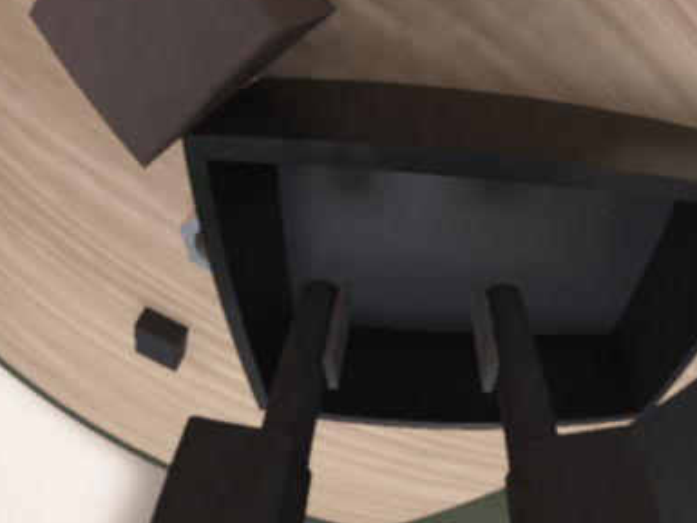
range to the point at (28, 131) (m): 0.135
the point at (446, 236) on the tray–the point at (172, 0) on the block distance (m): 0.104
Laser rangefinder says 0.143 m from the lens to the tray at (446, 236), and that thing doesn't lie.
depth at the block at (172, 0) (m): 0.061
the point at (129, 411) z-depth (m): 0.318
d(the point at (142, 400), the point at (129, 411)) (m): 0.045
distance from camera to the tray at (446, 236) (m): 0.143
